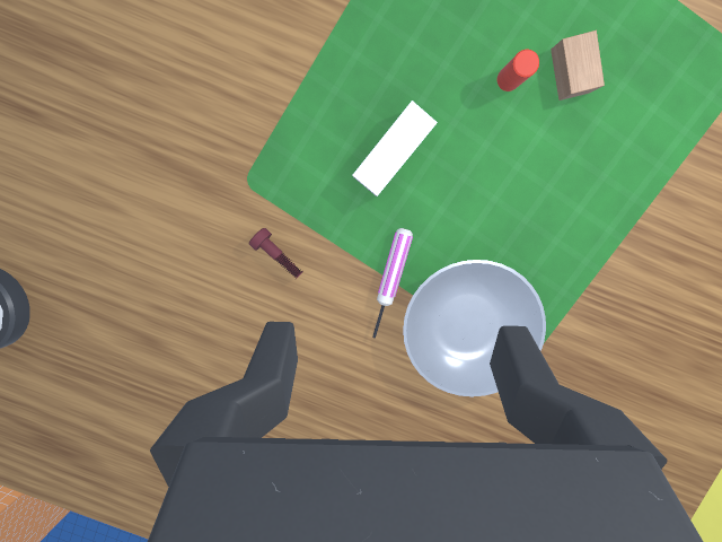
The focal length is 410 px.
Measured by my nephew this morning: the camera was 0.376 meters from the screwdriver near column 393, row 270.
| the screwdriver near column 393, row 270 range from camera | 0.376 meters |
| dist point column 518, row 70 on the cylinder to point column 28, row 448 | 0.592 meters |
